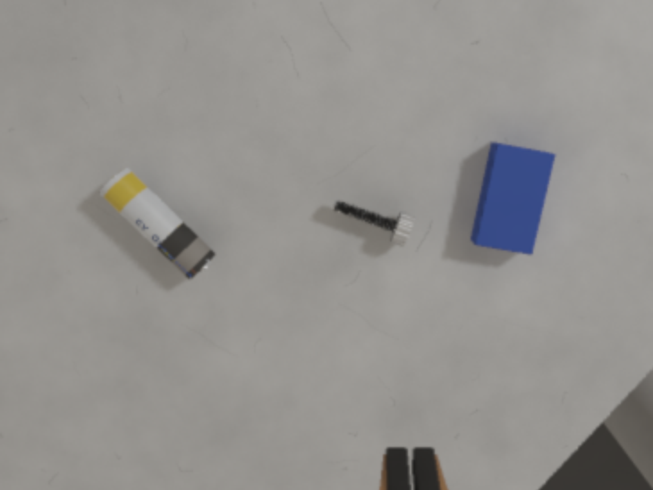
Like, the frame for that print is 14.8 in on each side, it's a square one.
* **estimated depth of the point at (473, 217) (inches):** 15.3
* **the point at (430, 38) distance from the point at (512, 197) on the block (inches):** 4
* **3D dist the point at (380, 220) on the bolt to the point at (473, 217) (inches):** 2.2
